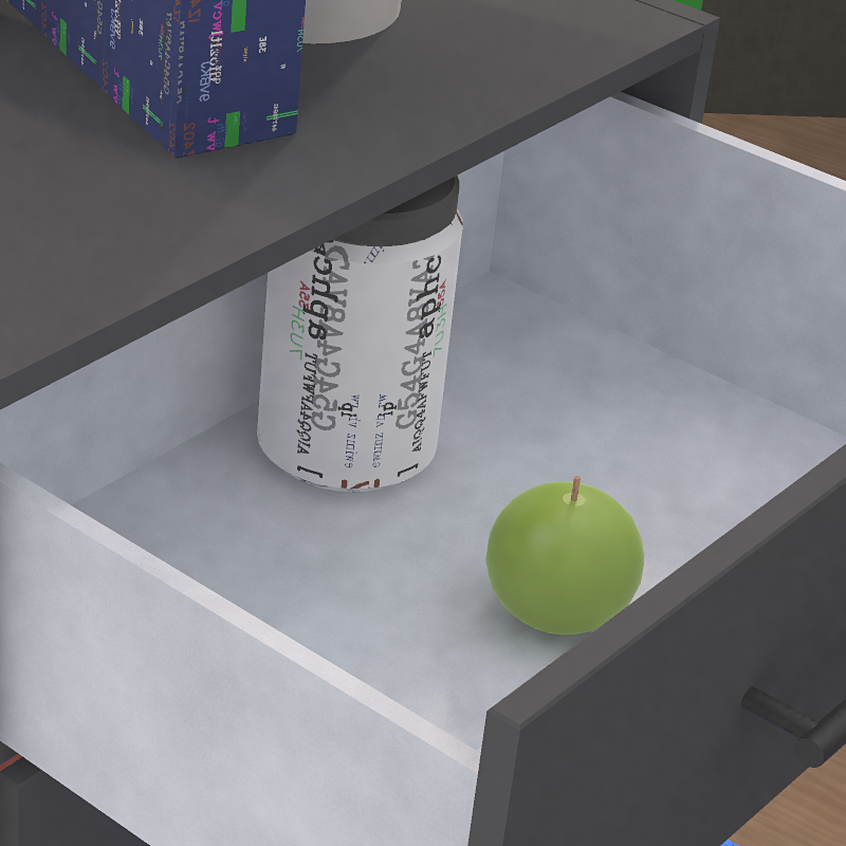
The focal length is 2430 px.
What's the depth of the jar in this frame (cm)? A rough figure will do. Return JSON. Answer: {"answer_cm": 99}
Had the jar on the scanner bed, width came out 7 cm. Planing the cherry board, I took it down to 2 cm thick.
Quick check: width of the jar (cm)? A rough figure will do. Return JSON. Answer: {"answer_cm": 7}
